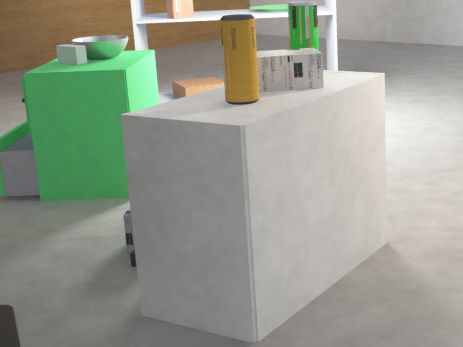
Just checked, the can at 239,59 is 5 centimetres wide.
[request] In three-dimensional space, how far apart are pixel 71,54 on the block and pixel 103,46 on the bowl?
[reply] 8 centimetres
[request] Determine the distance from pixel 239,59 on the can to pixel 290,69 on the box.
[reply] 13 centimetres
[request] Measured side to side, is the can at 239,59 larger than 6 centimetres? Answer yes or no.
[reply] no
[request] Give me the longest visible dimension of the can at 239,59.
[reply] 13 centimetres
